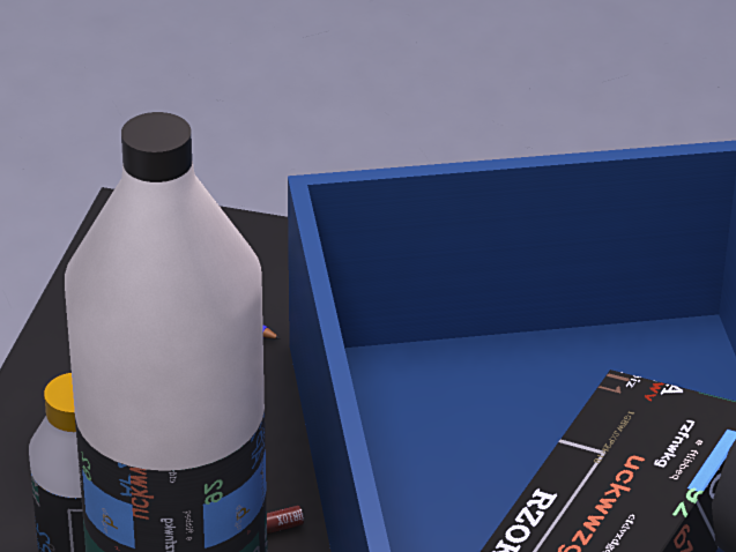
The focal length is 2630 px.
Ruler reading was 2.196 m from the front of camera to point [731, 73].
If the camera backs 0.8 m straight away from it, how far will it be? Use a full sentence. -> That comes to 2.996 m.
